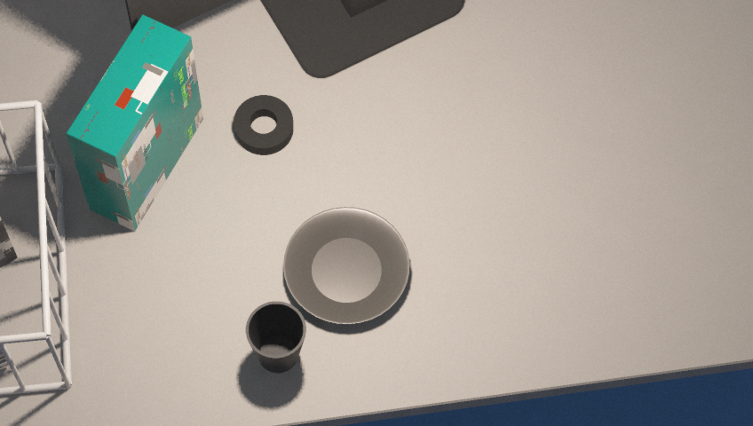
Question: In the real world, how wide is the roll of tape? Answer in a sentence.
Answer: Edge to edge, the roll of tape spans 0.07 m.

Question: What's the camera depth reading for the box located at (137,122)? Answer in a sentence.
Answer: The scene depth at the box located at (137,122) is 1.91 m.

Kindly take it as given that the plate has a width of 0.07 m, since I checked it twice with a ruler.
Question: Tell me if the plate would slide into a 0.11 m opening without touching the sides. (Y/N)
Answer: Y

